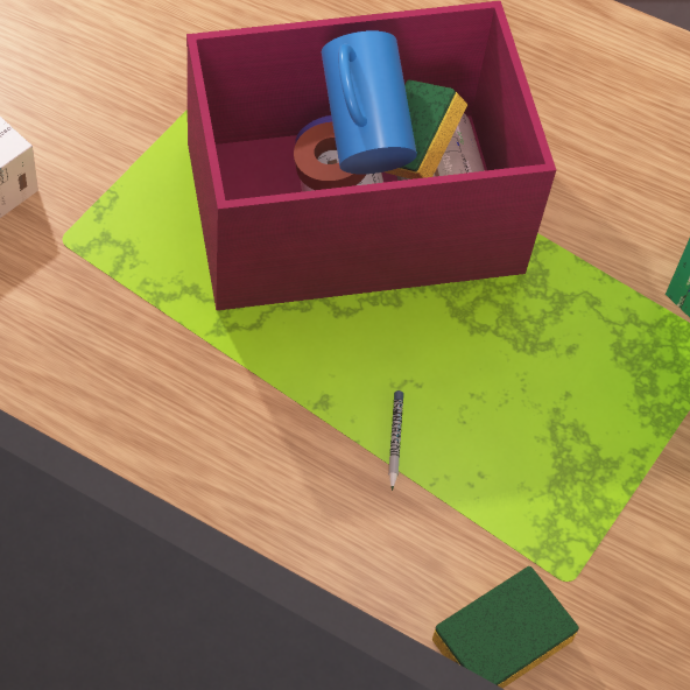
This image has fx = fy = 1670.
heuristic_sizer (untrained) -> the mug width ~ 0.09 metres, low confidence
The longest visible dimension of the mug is 0.13 metres.
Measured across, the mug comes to 0.07 metres.
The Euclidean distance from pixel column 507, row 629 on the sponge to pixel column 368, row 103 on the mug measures 0.46 metres.
